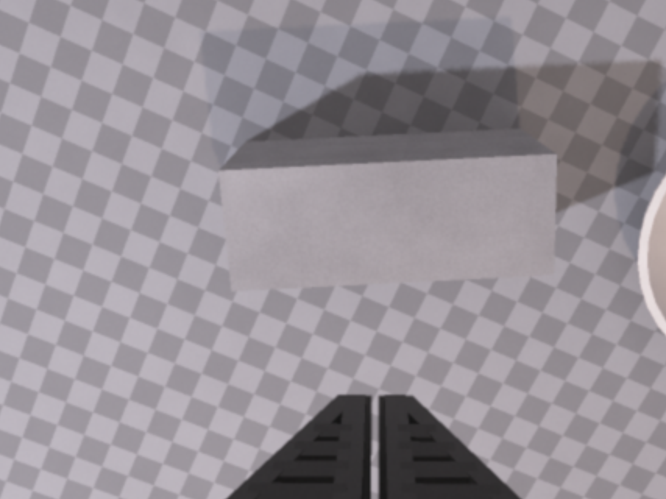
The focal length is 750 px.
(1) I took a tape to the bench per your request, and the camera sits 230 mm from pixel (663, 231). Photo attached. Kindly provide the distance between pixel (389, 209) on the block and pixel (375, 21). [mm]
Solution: 65 mm
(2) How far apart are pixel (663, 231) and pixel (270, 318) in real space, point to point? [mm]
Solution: 130 mm
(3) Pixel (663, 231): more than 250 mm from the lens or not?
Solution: no
